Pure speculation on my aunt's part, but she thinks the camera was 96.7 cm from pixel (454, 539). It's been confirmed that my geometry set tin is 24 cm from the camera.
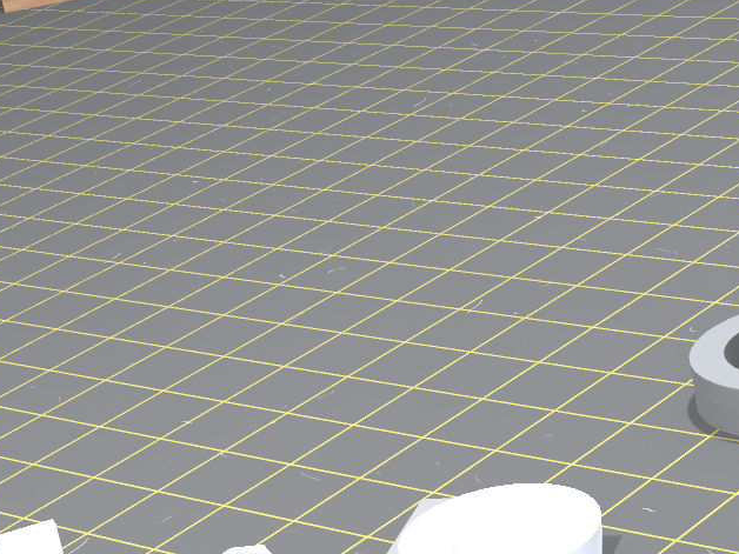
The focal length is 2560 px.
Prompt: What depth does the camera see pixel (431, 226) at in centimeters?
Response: About 150.7 centimetres

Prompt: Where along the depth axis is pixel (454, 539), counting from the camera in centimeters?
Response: About 96.1 centimetres

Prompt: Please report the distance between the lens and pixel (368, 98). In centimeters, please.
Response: About 179.1 centimetres

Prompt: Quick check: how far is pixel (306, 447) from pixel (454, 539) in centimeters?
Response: About 28.2 centimetres

